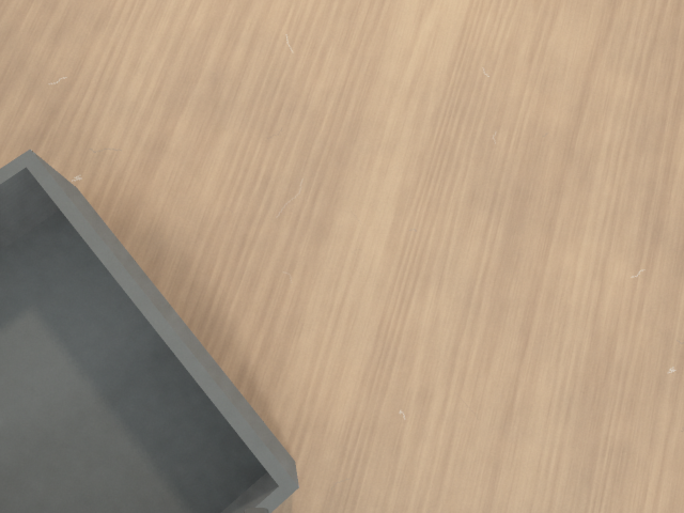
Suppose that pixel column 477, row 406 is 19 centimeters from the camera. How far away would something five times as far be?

95 centimeters

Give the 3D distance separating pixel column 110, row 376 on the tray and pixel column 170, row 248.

4.6 centimeters

